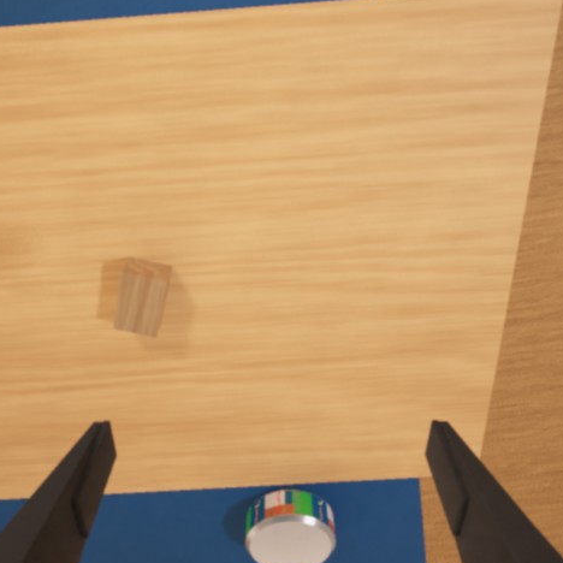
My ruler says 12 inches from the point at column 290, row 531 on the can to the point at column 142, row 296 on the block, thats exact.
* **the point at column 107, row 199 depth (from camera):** 15.5 inches
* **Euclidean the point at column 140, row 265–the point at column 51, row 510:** 12.3 inches
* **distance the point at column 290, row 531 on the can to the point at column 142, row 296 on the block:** 12 inches
